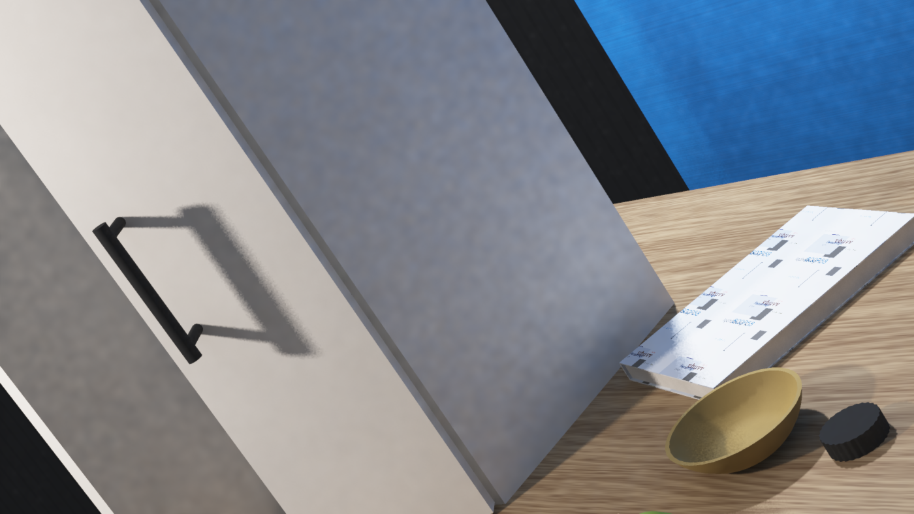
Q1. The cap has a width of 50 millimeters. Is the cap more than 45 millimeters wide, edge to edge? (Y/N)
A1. Y

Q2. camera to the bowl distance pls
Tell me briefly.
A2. Along the camera's viewing axis, the bowl is 1443 millimeters out.

